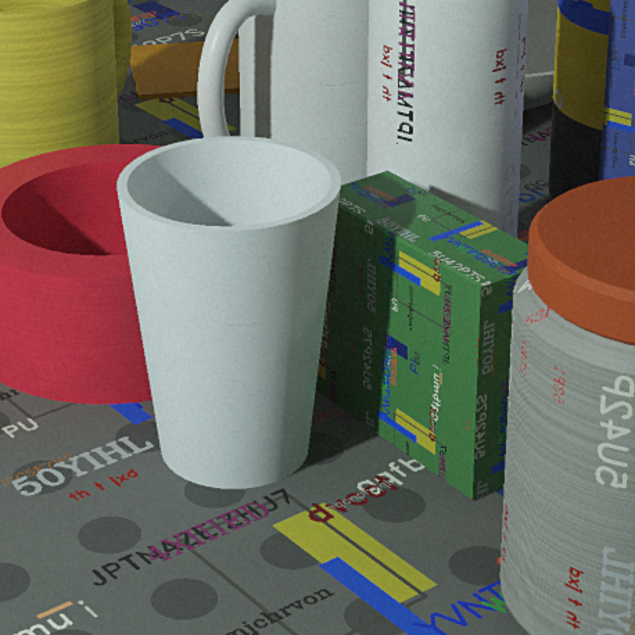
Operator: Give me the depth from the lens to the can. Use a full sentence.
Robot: Measured from the camera, the can is 0.639 m away.
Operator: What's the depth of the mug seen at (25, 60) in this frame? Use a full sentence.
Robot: The camera sees the mug seen at (25, 60) at a depth of 0.743 m.
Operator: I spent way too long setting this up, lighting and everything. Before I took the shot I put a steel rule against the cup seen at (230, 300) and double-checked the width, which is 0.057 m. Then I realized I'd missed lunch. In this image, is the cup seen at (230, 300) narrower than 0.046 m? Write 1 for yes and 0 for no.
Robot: 0
